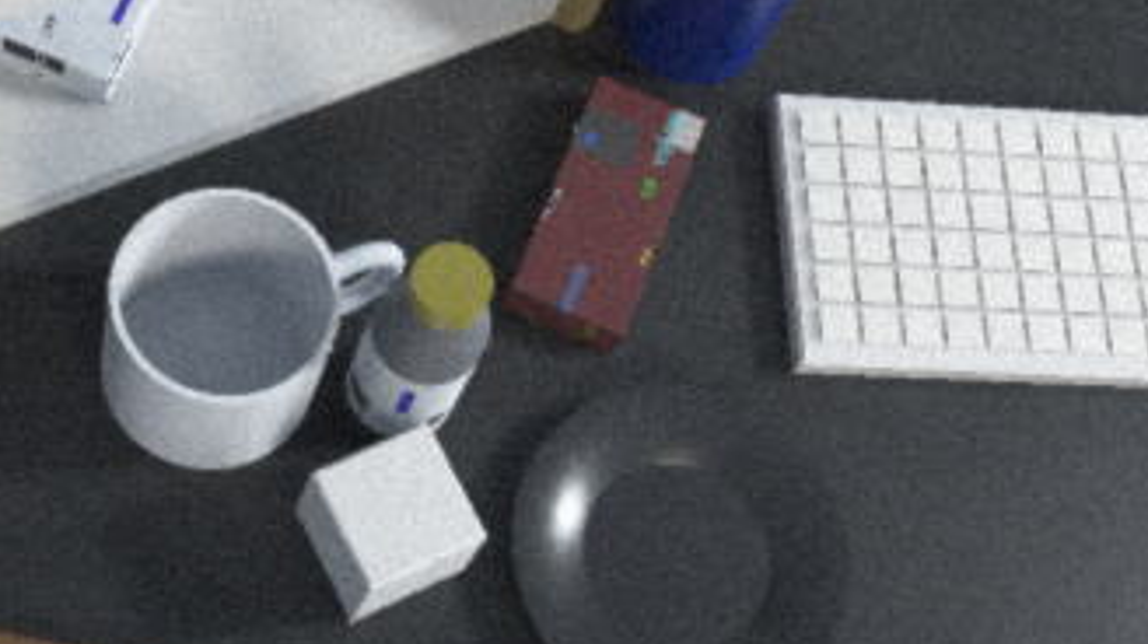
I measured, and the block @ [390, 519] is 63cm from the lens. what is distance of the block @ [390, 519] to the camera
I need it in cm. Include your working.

Distance = 63.0 cm (as stated)
There's nothing to calculate: the depth is 63.0 cm.
